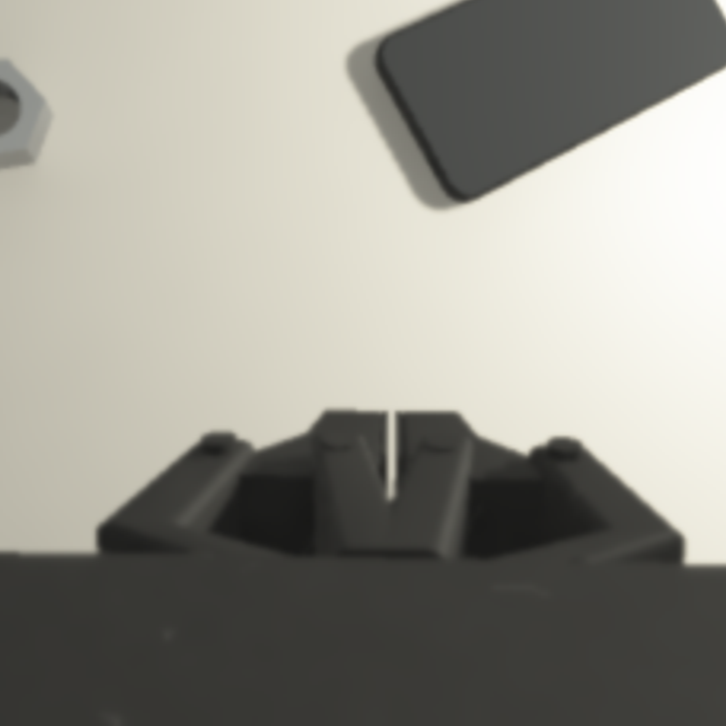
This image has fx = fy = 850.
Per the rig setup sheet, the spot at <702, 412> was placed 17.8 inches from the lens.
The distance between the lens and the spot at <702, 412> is 17.8 inches.
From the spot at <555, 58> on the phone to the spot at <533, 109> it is 1.3 inches.
